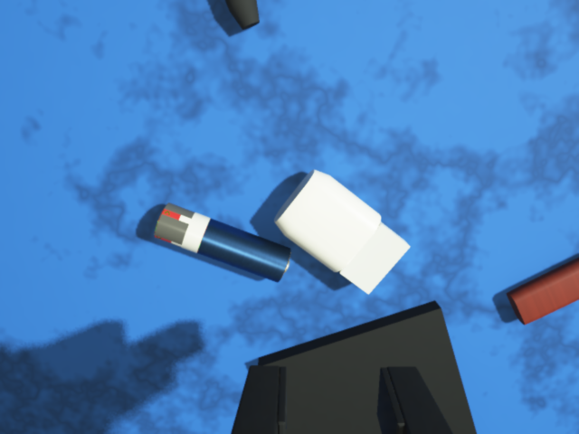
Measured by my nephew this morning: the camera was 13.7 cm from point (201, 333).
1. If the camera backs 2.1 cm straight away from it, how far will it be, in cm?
15.8
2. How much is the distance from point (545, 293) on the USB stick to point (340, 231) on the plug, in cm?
6.4
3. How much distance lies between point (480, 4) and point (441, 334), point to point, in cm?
9.1
